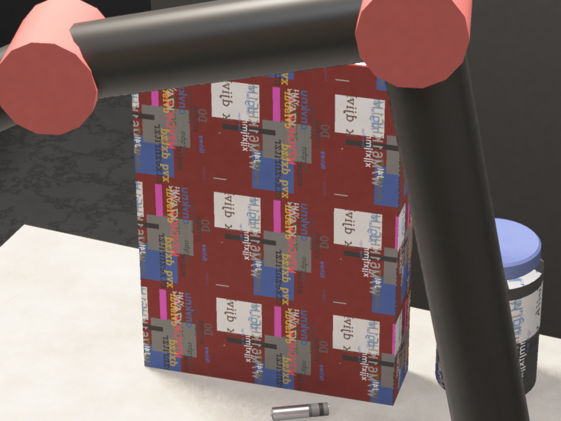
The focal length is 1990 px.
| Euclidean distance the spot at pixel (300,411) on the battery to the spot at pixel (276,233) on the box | 5.6 in |
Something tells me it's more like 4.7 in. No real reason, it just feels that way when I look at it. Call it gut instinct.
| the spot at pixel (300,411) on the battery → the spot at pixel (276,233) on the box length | 5.6 in |
